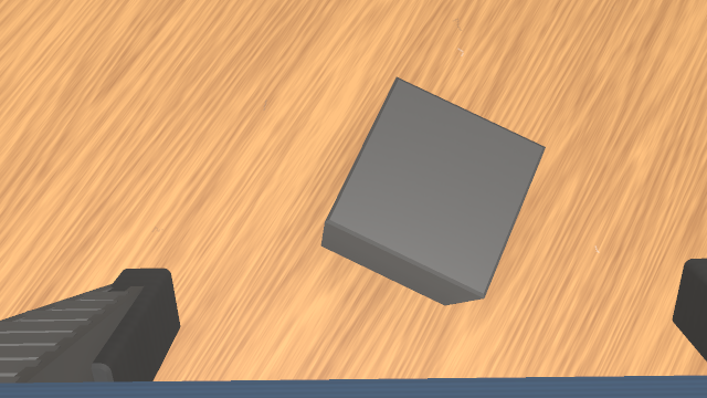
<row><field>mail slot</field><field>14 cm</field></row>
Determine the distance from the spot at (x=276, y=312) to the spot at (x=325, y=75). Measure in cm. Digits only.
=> 8.8
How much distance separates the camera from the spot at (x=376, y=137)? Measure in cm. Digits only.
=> 16
